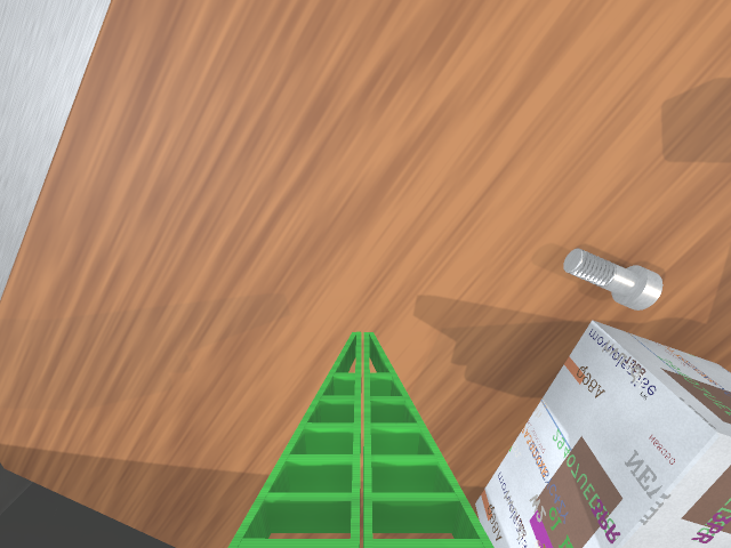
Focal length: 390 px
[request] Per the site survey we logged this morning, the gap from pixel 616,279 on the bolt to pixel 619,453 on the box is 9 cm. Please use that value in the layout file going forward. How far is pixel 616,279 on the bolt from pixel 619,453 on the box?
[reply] 9 cm
